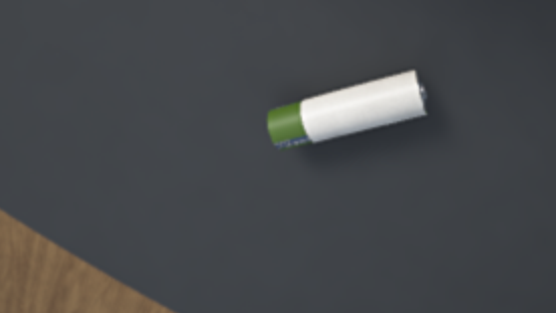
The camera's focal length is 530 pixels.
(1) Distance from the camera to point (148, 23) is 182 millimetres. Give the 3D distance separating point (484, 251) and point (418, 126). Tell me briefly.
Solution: 62 millimetres
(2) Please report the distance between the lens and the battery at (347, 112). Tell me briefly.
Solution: Depth: 167 millimetres.
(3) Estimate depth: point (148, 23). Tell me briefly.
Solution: Using the given value, 182 millimetres.
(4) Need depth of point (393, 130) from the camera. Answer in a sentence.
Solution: The depth is 182 millimetres.
